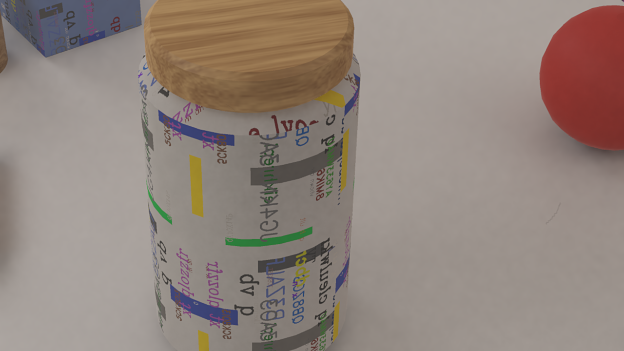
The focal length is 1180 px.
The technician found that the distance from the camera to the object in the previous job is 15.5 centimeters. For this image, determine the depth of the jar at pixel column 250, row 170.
37.4 centimeters
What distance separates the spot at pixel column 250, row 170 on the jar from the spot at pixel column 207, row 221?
2.7 centimeters
